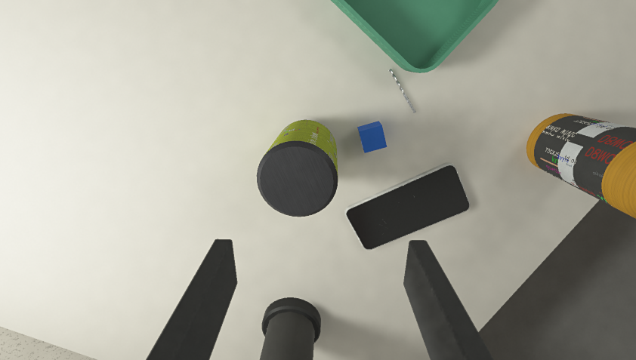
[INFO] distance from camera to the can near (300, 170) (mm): 267
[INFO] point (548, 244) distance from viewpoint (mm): 407
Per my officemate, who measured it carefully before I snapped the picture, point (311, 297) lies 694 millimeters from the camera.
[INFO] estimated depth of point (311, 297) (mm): 694
